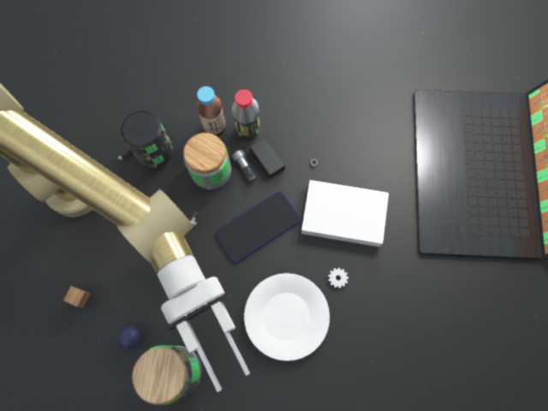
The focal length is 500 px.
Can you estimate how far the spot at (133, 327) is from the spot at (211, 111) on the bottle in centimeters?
approx. 41.5cm
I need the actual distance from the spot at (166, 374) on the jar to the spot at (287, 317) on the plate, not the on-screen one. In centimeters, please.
approx. 25.3cm
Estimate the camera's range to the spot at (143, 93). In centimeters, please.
approx. 105.1cm
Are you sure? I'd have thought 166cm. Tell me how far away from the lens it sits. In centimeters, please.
approx. 105.1cm
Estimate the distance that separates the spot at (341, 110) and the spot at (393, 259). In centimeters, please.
approx. 32.5cm
